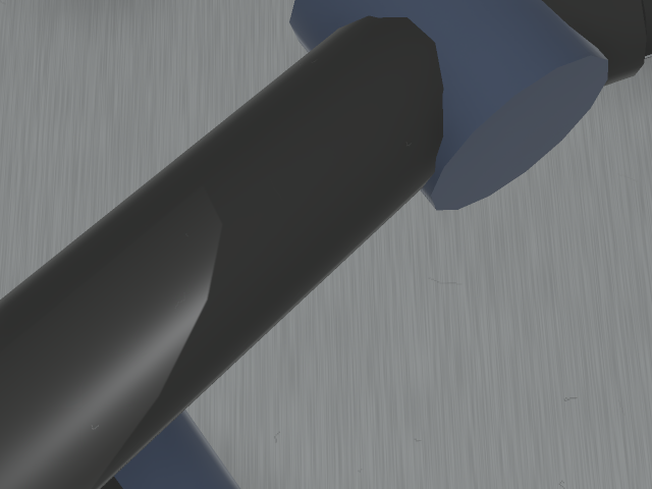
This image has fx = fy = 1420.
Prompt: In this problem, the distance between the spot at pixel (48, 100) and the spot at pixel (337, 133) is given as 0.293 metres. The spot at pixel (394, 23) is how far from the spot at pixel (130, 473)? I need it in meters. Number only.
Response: 0.158

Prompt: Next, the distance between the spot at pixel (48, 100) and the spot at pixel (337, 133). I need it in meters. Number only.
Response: 0.293

